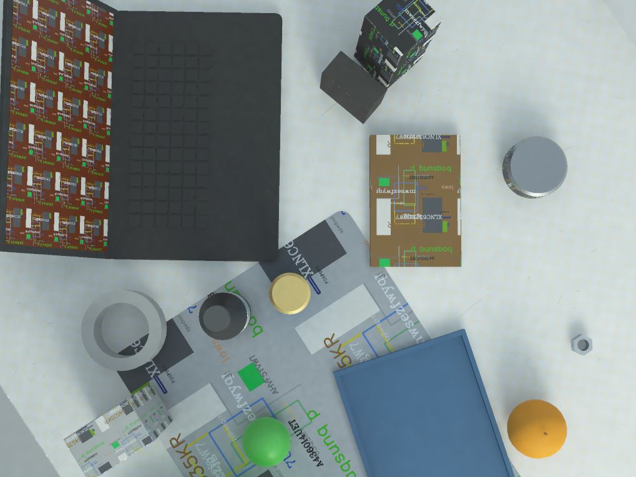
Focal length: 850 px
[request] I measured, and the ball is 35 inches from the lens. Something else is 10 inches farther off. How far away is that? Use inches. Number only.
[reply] 45
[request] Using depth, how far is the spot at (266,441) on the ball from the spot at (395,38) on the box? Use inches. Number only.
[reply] 16.8
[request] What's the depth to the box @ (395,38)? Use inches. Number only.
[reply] 32.3
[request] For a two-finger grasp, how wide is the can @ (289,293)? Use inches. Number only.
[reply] 1.6
